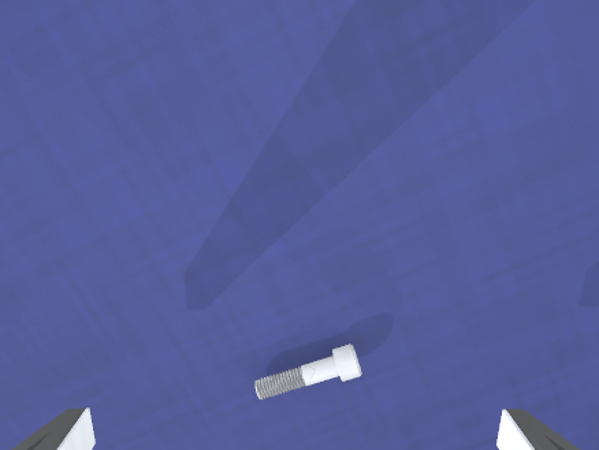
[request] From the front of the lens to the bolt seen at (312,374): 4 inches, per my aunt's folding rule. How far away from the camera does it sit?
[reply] It's 4 inches away.
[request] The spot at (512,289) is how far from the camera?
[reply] The depth is 4 inches.
